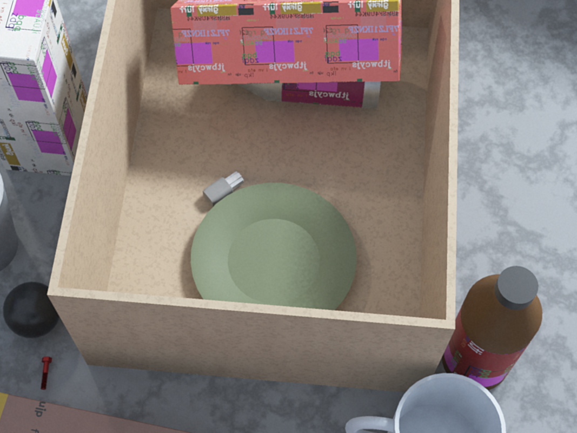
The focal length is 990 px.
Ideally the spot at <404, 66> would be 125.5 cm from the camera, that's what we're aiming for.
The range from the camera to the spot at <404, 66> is 102.3 cm.
